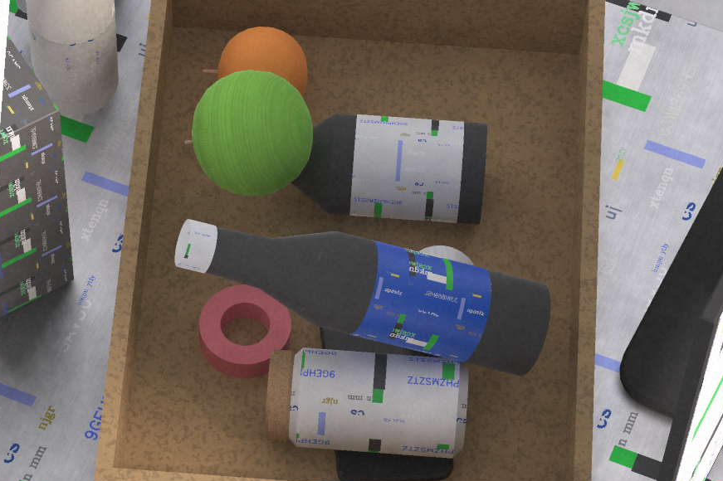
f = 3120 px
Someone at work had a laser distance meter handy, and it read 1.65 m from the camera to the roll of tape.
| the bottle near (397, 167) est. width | 0.05 m |
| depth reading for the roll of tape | 1.65 m |
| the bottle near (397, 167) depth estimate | 1.65 m |
